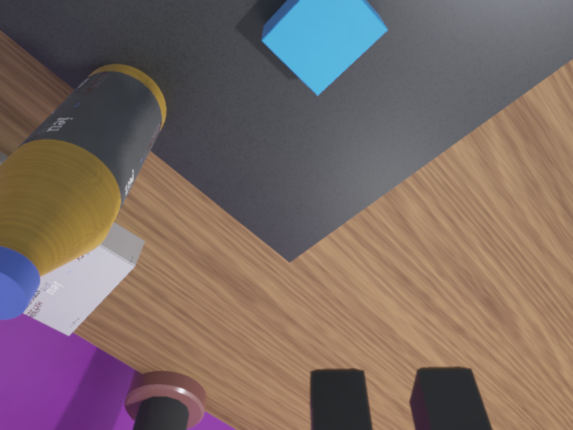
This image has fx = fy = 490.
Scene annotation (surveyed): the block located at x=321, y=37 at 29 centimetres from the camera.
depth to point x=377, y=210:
41 centimetres
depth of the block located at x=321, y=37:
29 centimetres
